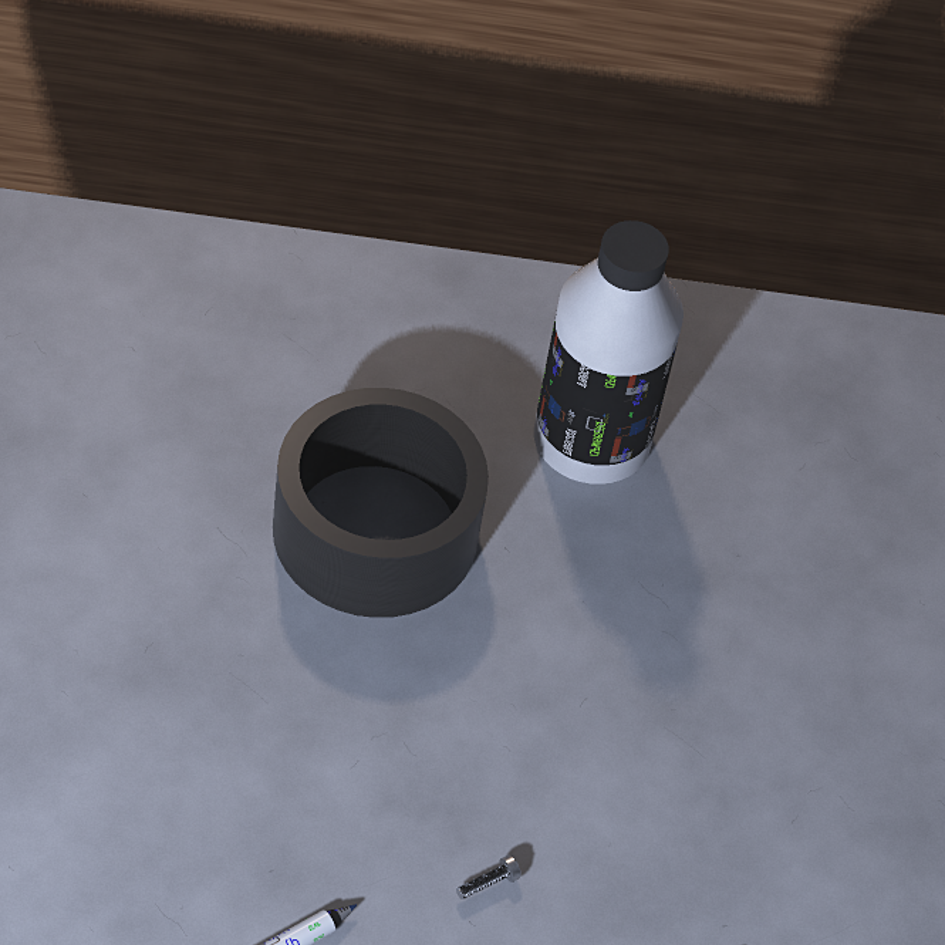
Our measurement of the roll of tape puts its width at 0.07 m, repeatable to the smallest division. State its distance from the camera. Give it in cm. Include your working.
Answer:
Real span = 7.0 cm (given)
Edge pixels: (276, 491), (482, 514)
Span in the image = √((482 - 276)² + (514 - 491)²) = 207 px
Focal length ≈ 2910 px
Depth = focal length × real span / span in the image = 2910 × 7.0 / 207 = 98.4 cm
